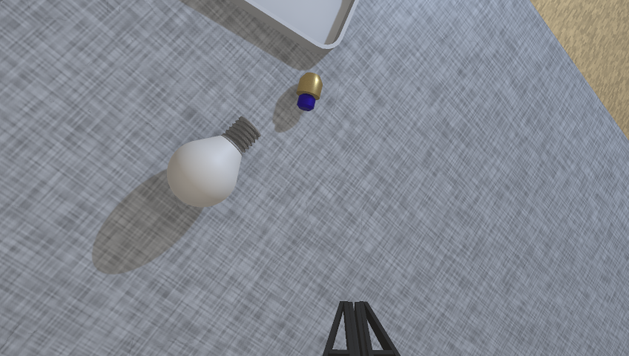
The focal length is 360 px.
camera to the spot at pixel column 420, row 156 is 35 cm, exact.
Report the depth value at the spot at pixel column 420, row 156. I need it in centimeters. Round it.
The depth is 35 cm.
